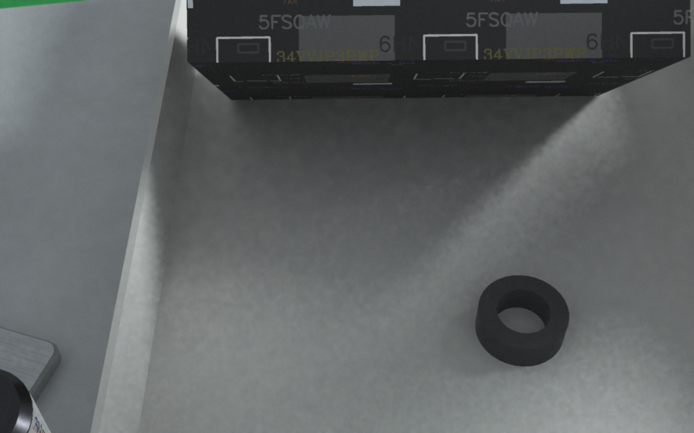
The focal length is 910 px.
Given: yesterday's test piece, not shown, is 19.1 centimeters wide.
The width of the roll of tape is 5.2 centimeters.
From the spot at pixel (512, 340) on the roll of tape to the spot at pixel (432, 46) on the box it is 17.5 centimeters.
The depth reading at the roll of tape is 52.6 centimeters.
